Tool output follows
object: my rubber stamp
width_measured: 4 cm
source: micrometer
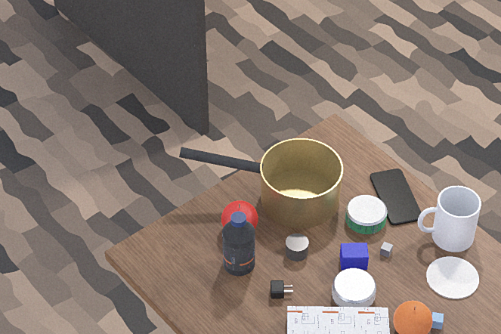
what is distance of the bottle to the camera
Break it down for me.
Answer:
Physical size ≈ 6.3 cm
Edge pixels: (222, 243), (255, 243)
Size in the image = 255 - 222 = 33 px
Focal length ≈ 1130 px
Depth = focal length × physical size / size in the image = 1130 × 6.3 / 33 = 215.7 cm
